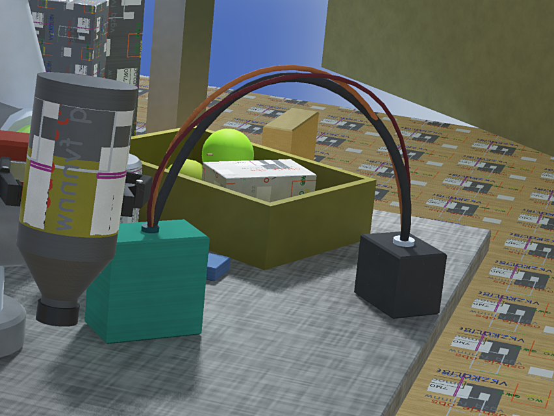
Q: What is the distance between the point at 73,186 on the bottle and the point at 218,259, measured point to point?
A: Around 62.2 cm
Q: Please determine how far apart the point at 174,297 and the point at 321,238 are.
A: Around 34.2 cm
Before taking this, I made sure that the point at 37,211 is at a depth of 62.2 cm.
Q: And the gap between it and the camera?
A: 62.2 cm
